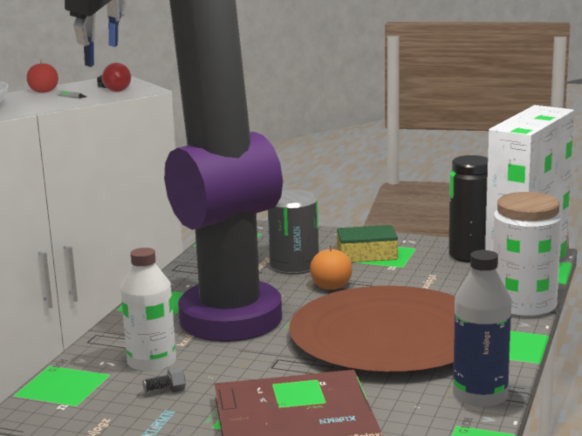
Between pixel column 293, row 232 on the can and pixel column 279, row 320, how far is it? 0.18 m
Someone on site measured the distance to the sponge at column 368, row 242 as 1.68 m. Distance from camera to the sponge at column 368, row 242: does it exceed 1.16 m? yes
